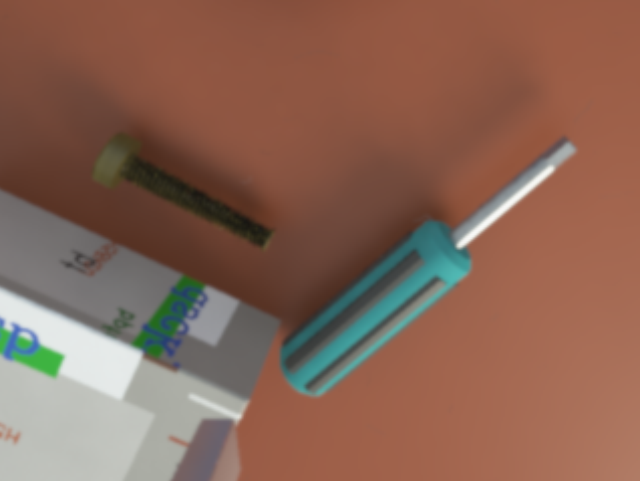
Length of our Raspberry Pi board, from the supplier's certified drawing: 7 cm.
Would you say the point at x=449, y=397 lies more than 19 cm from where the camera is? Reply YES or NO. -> YES.
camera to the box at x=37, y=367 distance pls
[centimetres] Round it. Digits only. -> 24
